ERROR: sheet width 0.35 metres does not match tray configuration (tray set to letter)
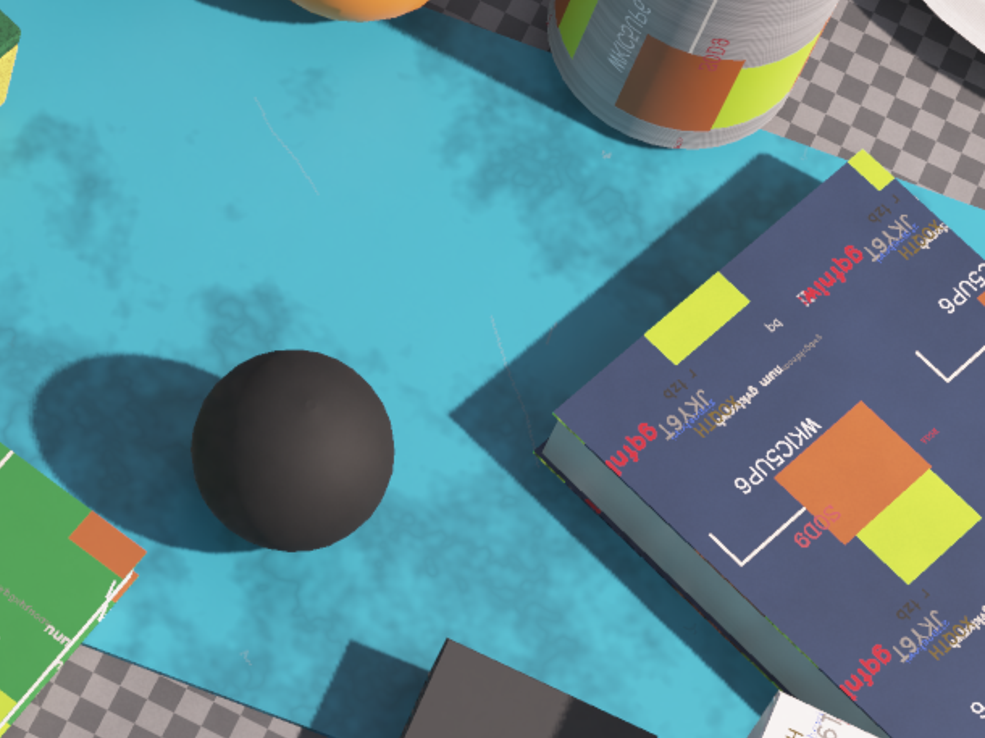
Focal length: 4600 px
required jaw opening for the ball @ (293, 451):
0.06 metres.
